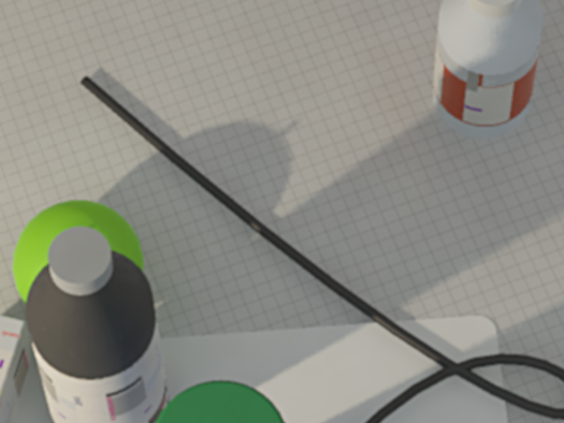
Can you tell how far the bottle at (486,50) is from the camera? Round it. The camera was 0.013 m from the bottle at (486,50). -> I think there's been a mix-up: it looks like 1.4 m, not 0.013 m.
